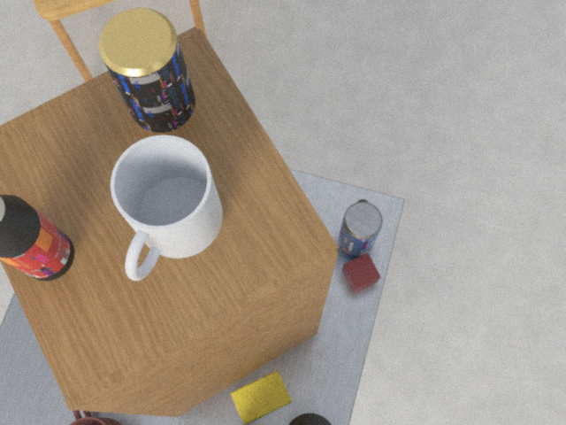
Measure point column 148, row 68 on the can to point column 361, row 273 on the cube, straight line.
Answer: 69.6cm.
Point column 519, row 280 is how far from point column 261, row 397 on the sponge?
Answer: 114.2cm.
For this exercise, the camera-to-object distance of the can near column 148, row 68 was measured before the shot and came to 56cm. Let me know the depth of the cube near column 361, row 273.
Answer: 117.7cm.
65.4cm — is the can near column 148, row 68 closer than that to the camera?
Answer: Yes.
